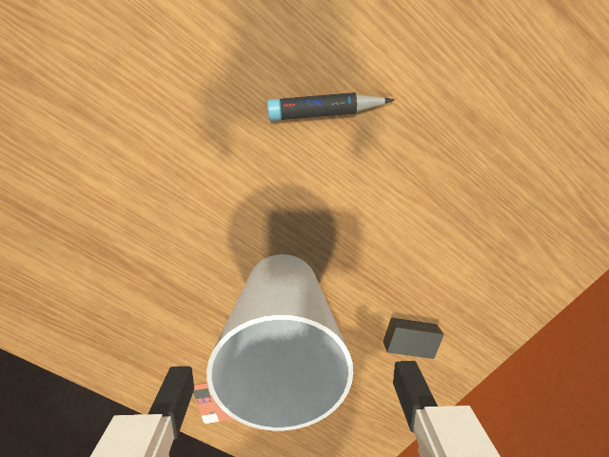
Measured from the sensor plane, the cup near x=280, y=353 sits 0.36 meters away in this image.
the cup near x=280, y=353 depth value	0.36 meters
